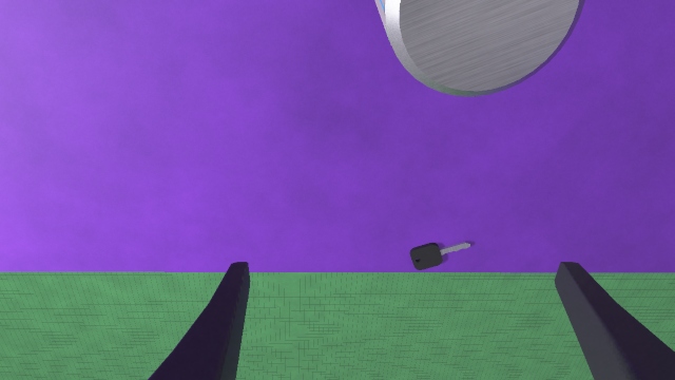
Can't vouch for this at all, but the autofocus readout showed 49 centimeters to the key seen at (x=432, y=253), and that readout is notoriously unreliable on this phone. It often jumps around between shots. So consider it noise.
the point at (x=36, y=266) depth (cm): 38.5
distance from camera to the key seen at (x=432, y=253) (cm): 39.2
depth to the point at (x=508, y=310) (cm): 168.3
